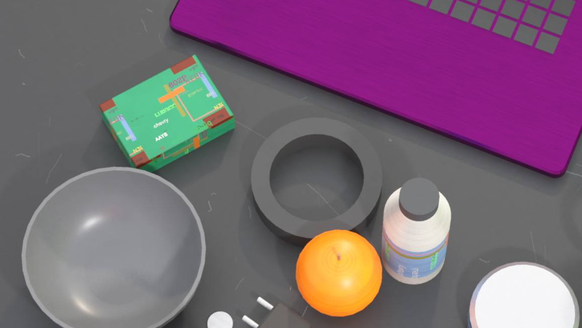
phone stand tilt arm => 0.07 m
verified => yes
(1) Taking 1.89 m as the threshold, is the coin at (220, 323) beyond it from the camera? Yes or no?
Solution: No
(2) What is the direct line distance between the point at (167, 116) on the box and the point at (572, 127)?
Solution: 0.33 m
